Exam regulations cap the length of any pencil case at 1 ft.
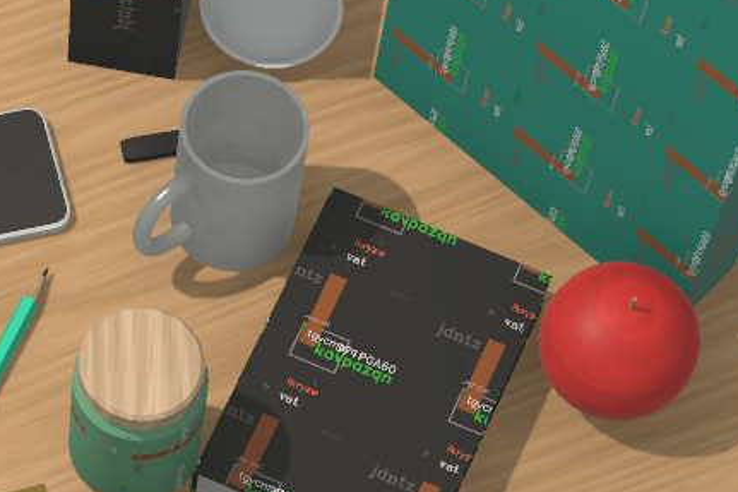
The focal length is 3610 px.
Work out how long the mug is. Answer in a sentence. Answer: The longest visible dimension of the mug is 0.4 ft.
